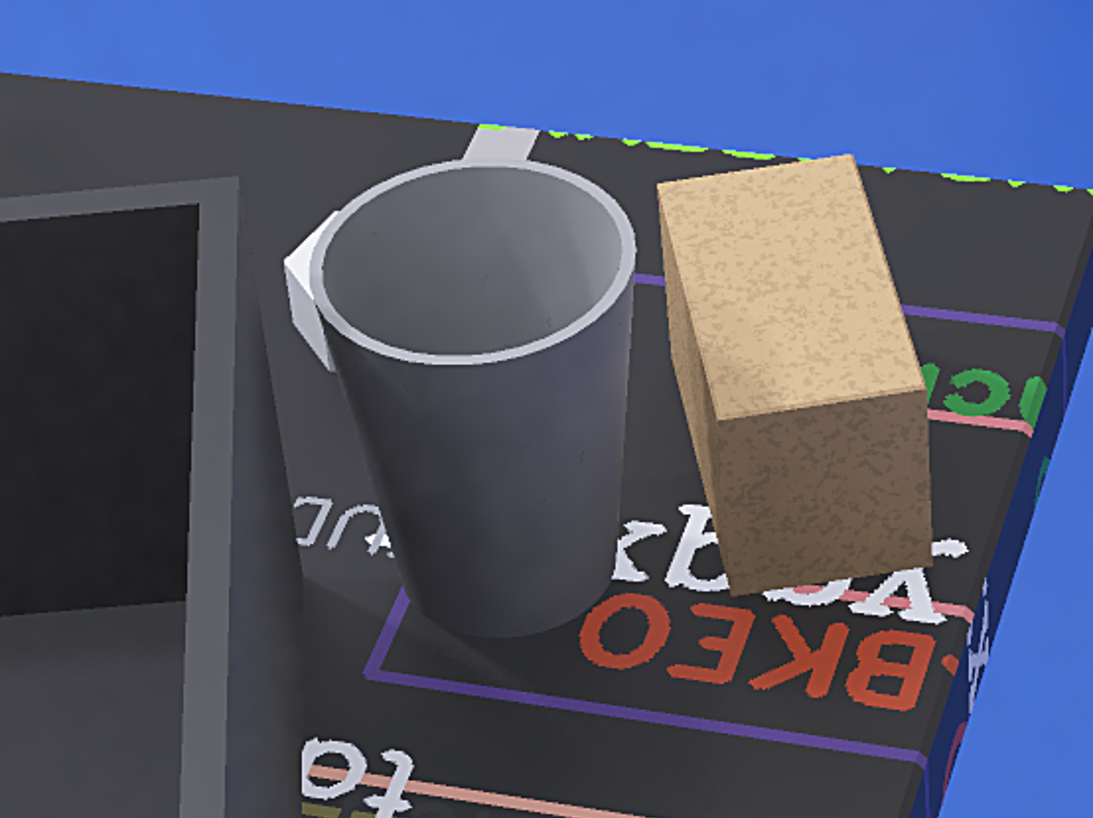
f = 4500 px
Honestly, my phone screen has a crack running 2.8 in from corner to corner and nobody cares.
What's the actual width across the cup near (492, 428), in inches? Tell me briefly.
Roughly 2.5 in.
